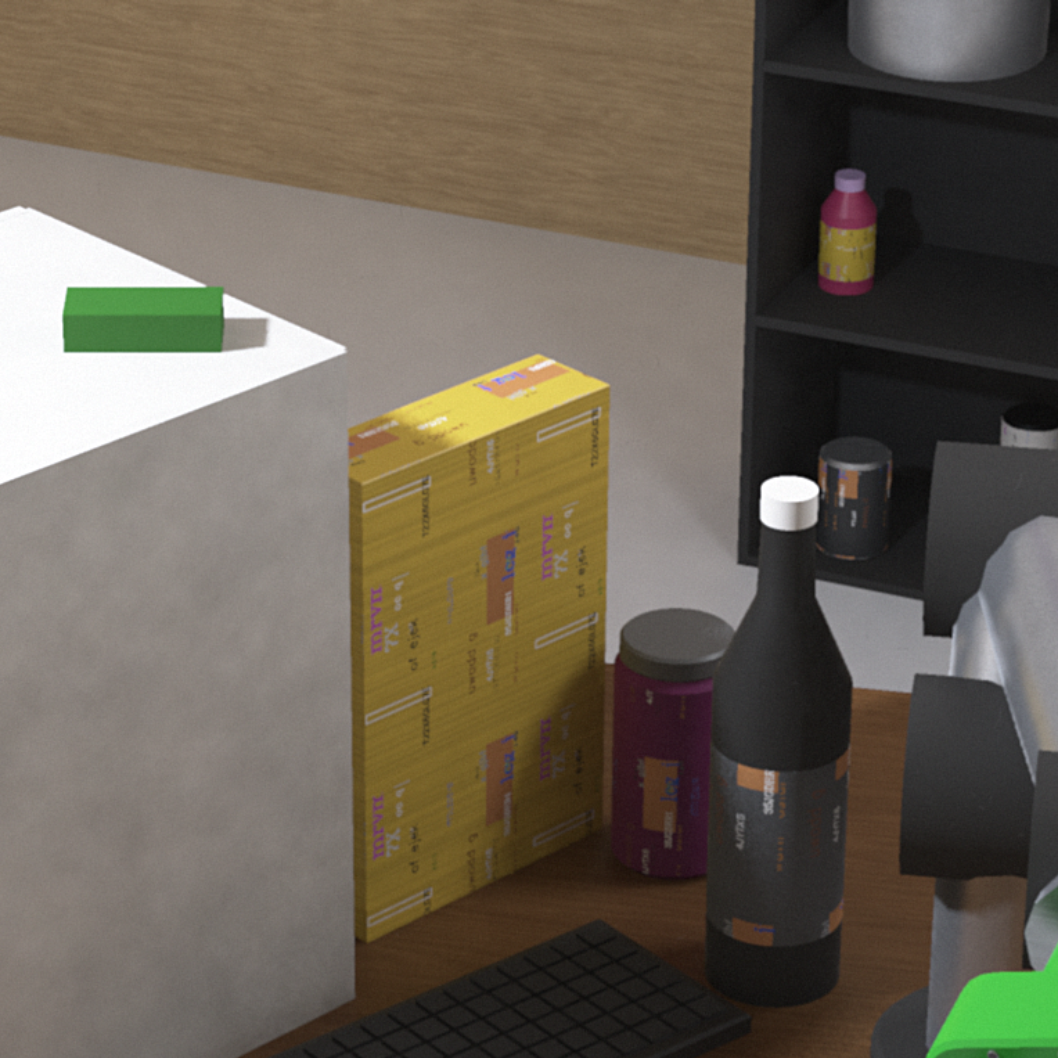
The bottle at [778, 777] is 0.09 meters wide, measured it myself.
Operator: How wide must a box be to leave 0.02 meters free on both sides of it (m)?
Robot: 0.13 meters
